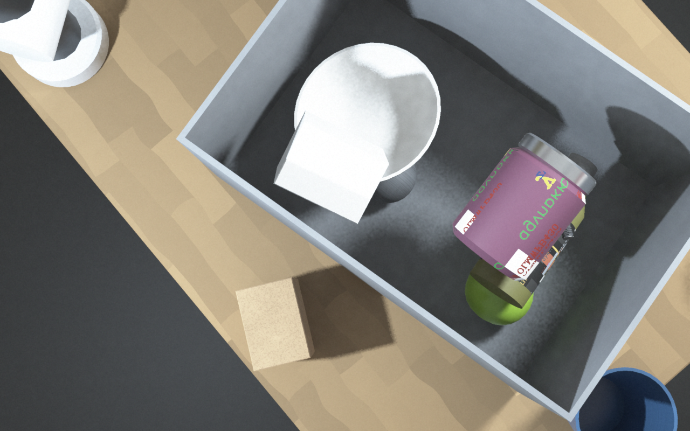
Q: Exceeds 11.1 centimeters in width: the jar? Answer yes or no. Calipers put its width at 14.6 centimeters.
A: Yes
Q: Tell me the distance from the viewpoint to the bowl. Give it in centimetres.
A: 123.8 centimeters from the camera.
